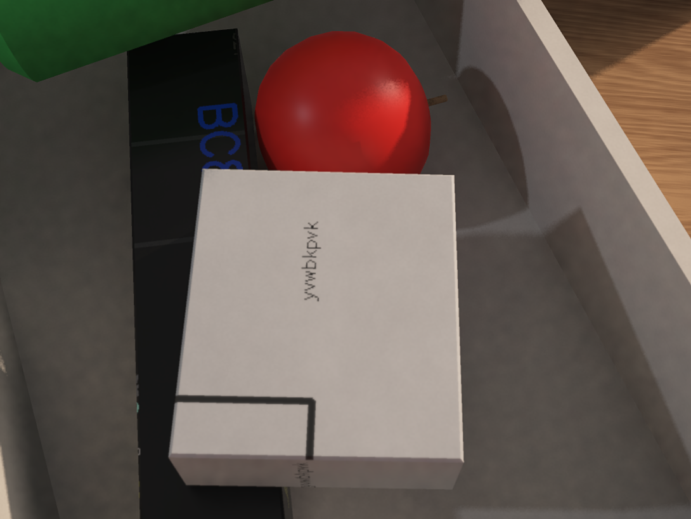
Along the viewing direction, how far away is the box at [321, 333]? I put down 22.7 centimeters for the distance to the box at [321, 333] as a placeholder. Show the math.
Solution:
Physical size ≈ 7.1 cm
Endpoints: (184, 326), (458, 331)
Apparent size = √((458 − 184)² + (331 − 326)²) = 274 px
Focal length ≈ 900 px
Depth = focal length × physical size ÷ apparent size = 900 × 7.1 ÷ 274 = 23.3 cm
